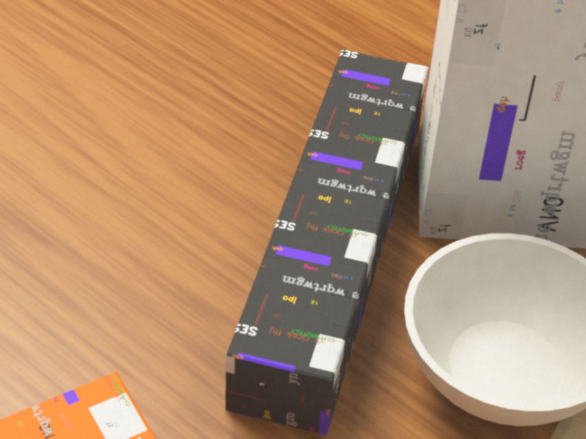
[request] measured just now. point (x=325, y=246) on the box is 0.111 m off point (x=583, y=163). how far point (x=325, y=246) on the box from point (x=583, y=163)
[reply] 0.111 m
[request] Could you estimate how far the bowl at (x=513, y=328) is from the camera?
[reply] ~0.552 m
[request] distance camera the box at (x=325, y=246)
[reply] ~0.535 m
